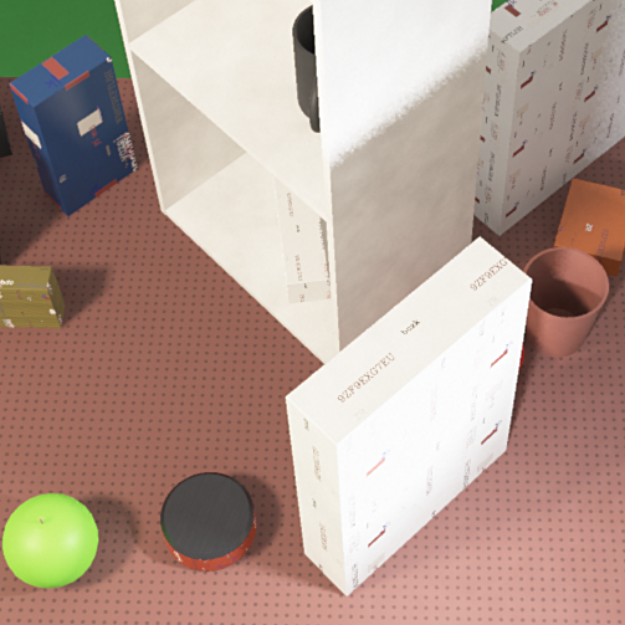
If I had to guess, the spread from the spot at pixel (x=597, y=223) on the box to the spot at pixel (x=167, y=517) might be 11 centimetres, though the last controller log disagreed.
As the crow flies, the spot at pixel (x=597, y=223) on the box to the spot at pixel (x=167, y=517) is 53 centimetres.
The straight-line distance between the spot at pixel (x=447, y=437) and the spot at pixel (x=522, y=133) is 33 centimetres.
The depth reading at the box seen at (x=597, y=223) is 147 centimetres.
